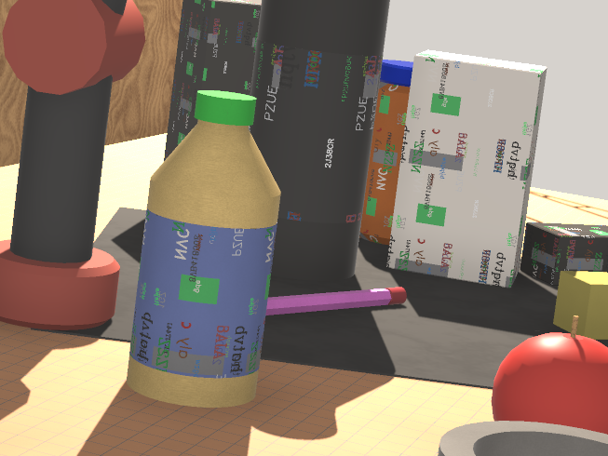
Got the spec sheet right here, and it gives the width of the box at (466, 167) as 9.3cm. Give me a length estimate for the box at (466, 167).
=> Approximately 15.9cm.
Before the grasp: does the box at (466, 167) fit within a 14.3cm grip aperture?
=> Yes.
